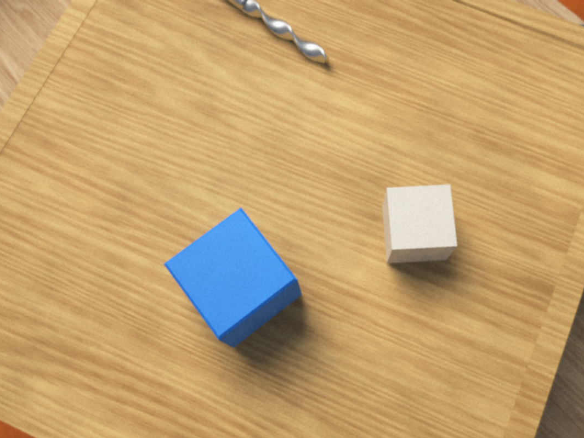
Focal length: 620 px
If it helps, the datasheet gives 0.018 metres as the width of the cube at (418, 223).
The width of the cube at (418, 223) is 0.018 metres.
